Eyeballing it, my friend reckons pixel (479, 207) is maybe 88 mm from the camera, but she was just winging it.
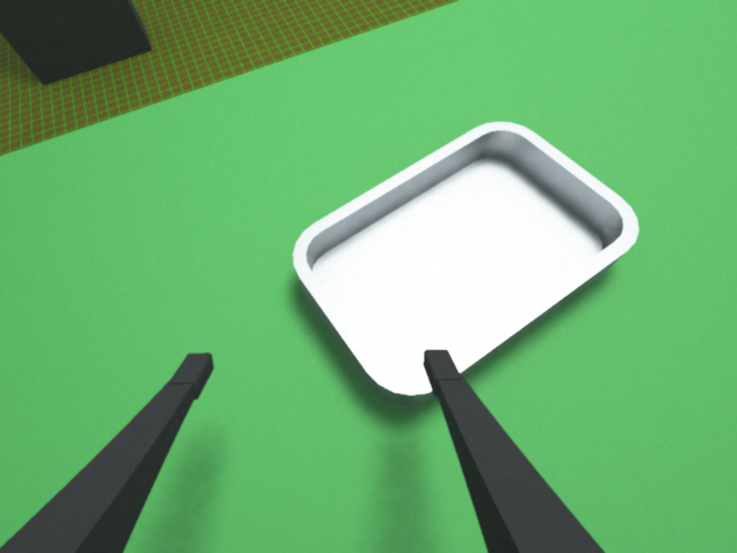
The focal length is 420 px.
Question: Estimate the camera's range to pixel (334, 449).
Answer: 199 mm.

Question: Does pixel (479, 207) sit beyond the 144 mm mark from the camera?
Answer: Yep.

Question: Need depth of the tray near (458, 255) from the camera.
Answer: 245 mm.

